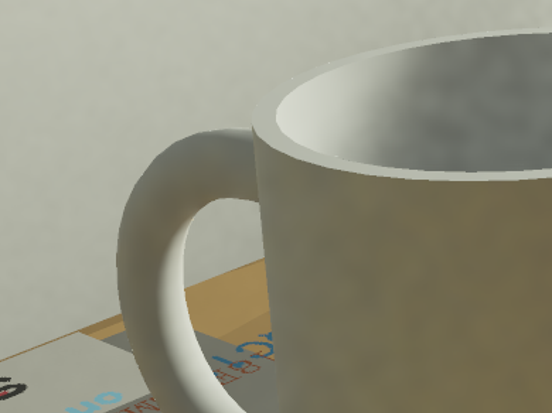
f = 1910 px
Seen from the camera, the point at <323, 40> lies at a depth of 68.4 centimetres.
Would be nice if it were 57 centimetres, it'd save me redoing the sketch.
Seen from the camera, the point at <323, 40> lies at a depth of 68.4 centimetres.
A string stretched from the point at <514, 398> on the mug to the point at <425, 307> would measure 1.4 centimetres.
